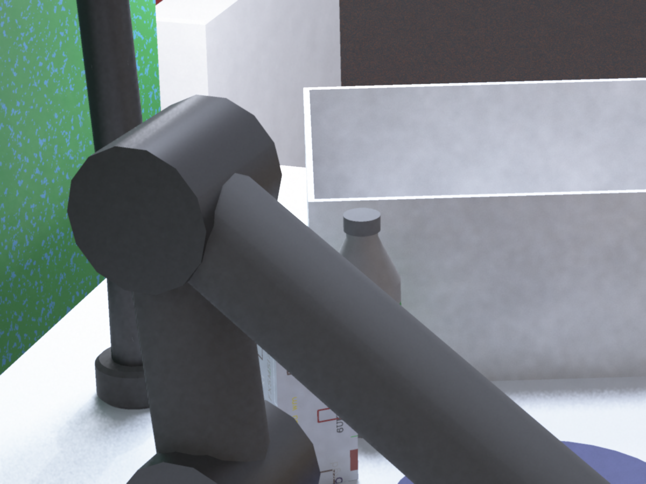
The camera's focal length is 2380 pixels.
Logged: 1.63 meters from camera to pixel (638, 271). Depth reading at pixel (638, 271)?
1.63 meters
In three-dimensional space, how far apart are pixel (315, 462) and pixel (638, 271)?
0.38 meters
